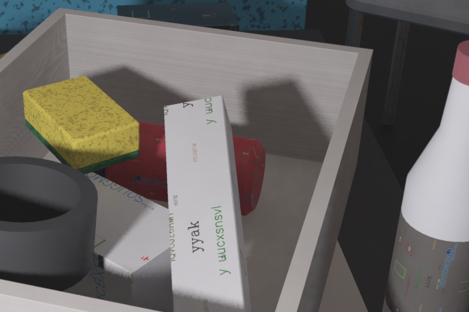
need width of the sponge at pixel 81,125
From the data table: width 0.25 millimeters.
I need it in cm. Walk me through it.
0.25 millimeters can't be right, so I'll go by the picture.
Distance from the camera ≈ 68.3 cm
Opposite edges: (54, 155), (106, 94)
Apparent size = sqrt((106 - 54)^2 + (155 - 94)^2) = 80 px
Focal length ≈ 860 px
Physical size = distance from the camera * apparent size / focal length = 68.3 * 80 / 860 = 6.4 cm
